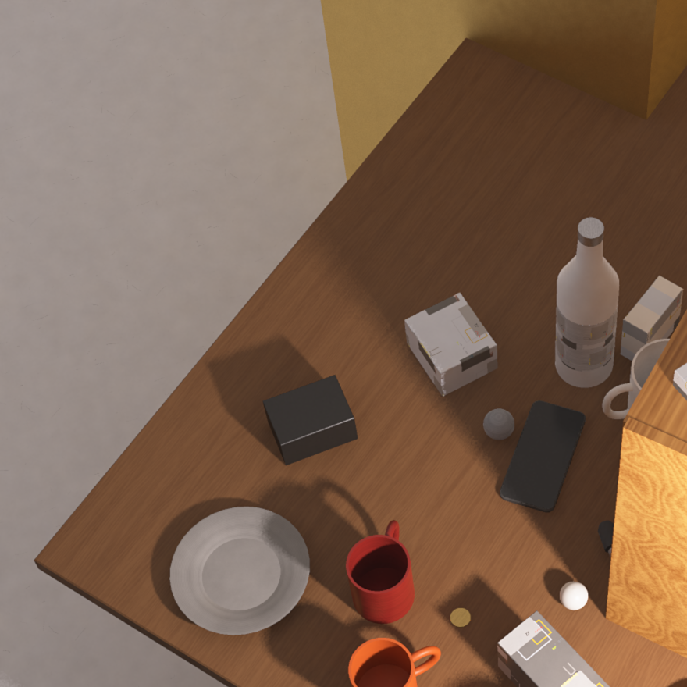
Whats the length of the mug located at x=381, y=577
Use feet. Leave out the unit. 0.4
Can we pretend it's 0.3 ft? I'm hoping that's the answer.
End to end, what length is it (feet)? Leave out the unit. 0.4
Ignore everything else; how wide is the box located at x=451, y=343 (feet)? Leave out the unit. 0.3
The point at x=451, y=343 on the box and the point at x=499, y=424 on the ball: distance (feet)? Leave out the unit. 0.4
